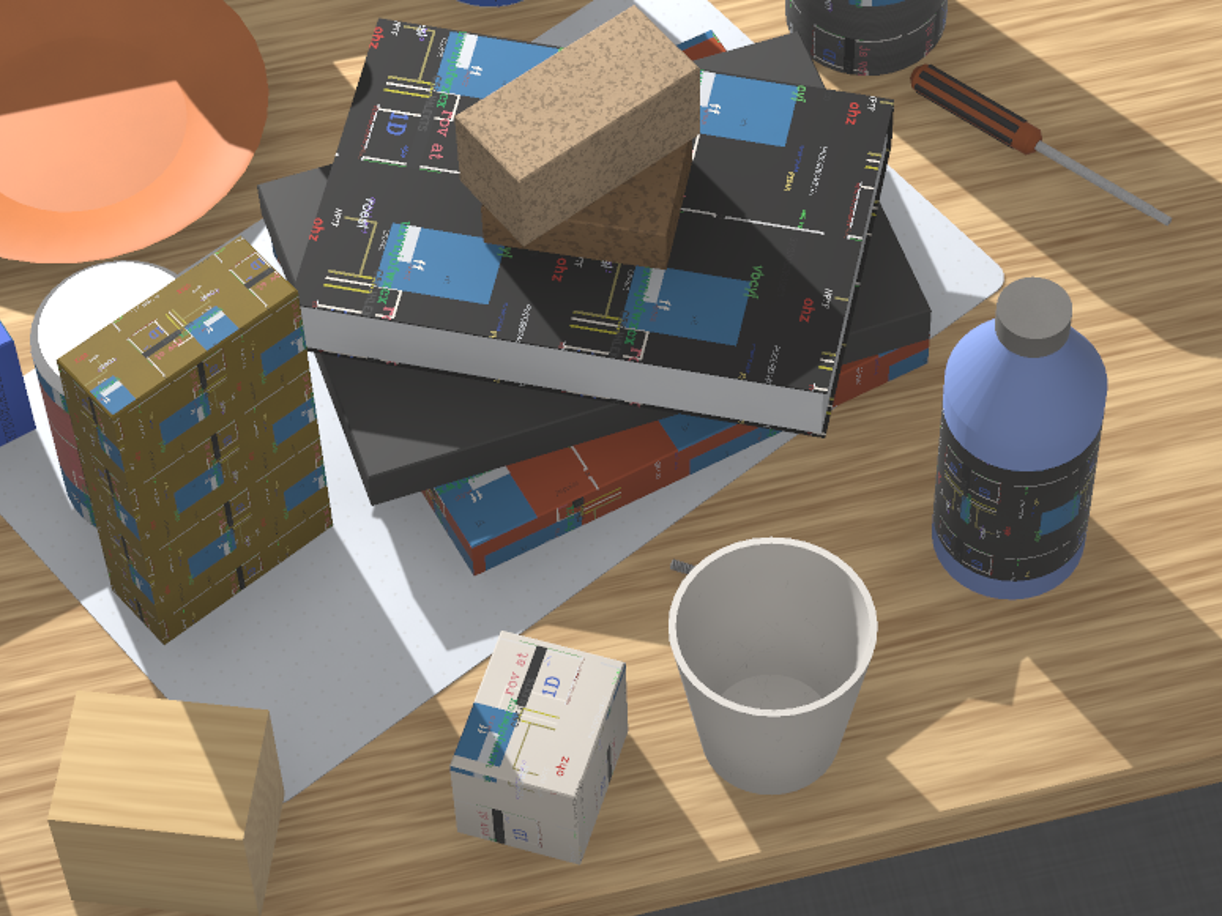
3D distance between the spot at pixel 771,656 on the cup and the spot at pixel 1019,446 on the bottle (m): 0.15
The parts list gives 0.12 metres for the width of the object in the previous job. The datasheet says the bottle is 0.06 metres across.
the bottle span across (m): 0.06
